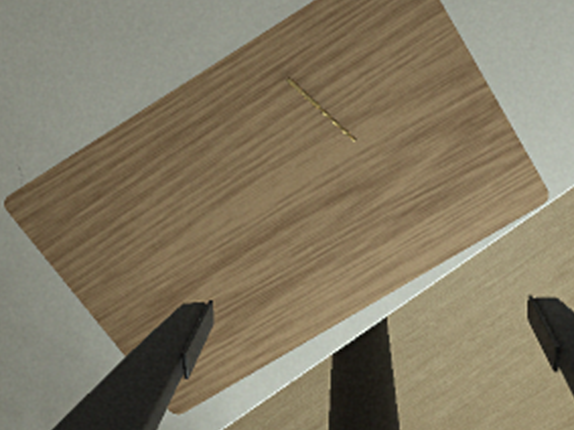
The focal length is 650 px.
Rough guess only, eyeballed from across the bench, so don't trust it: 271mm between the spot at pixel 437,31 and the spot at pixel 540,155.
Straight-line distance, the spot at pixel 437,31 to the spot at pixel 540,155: 116mm.
